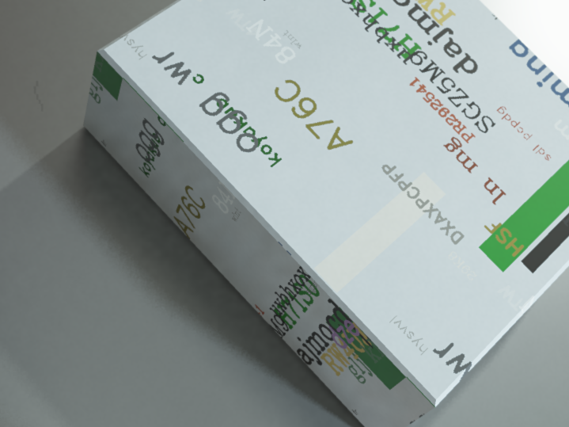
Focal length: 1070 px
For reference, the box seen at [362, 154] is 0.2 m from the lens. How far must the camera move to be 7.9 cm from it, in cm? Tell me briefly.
It works out to 12.1 cm.

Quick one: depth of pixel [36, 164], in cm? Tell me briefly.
21.5 cm from the camera.

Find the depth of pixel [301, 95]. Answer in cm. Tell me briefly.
Depth: 20.2 cm.

